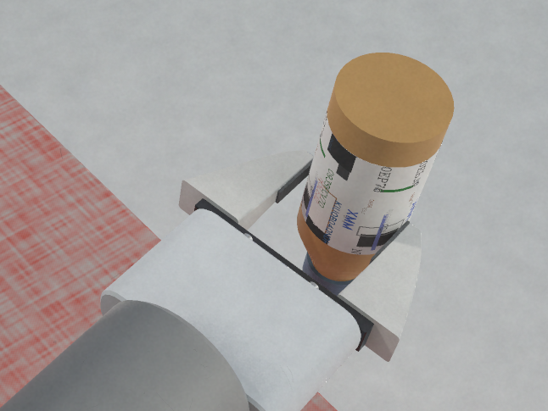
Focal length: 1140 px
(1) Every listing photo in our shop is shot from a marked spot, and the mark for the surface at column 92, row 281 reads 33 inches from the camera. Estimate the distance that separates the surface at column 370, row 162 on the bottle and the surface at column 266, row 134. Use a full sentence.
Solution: As the crow flies, the surface at column 370, row 162 on the bottle to the surface at column 266, row 134 is 76.7 inches.
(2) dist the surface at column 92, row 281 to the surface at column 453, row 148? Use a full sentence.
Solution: The direct distance between the surface at column 92, row 281 and the surface at column 453, row 148 works out to 69.1 inches.
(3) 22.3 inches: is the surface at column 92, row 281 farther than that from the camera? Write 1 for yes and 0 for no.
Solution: 1
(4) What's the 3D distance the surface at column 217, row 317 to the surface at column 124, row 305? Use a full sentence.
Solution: The direct distance between the surface at column 217, row 317 and the surface at column 124, row 305 works out to 1.9 inches.
